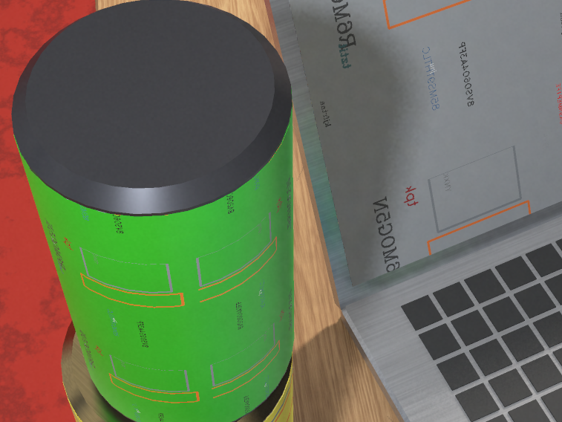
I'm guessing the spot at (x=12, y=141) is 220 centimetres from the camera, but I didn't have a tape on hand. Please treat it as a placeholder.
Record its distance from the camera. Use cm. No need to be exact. Roughly 162 centimetres.
